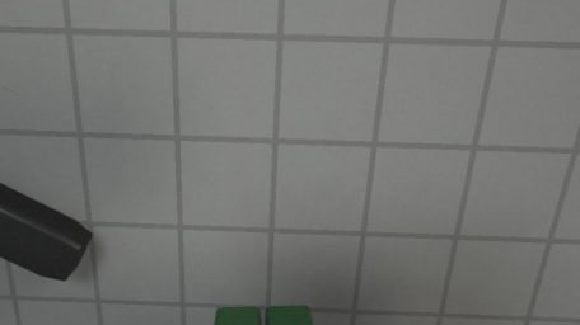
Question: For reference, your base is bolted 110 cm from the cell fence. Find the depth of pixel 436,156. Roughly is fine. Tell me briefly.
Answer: 11 cm or so.

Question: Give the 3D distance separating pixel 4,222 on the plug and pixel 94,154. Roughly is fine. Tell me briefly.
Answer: My estimate is 3 cm.

